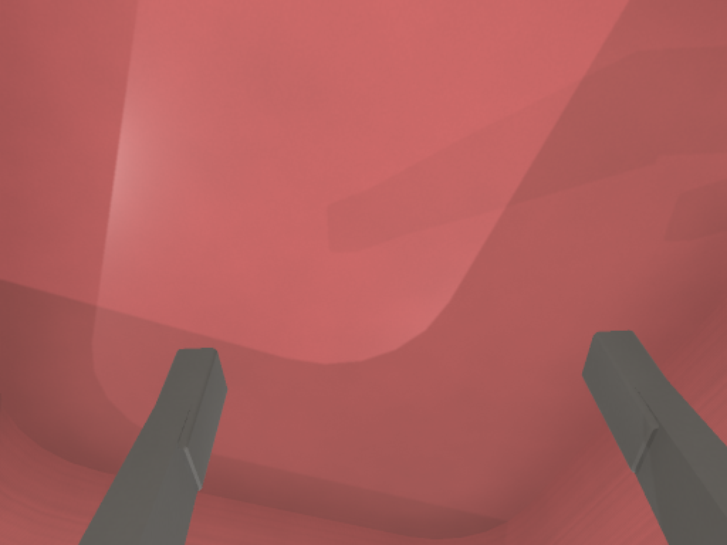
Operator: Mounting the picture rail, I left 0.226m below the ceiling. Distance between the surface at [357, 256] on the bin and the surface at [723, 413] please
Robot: 0.126m.
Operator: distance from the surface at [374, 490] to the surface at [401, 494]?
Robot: 0.013m.
